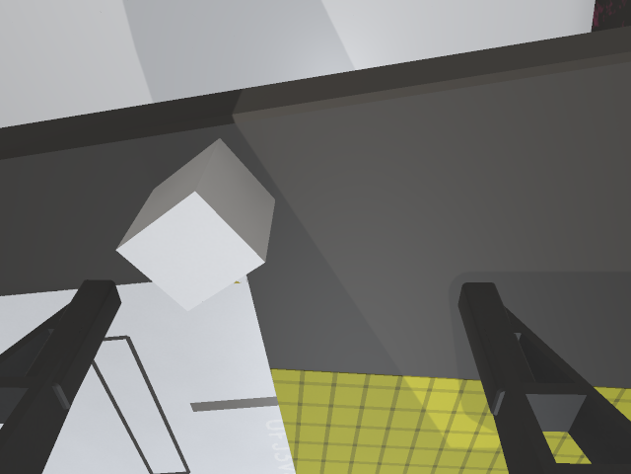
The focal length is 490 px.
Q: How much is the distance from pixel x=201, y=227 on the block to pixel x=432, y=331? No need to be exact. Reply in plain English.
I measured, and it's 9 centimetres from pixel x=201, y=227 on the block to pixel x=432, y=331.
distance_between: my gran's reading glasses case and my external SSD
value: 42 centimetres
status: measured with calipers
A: Based on your figure, 9 centimetres.
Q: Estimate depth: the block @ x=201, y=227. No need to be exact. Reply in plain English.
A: The camera is 10 centimetres from the block @ x=201, y=227.
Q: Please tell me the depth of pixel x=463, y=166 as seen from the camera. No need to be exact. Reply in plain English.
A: It's 13 centimetres away.
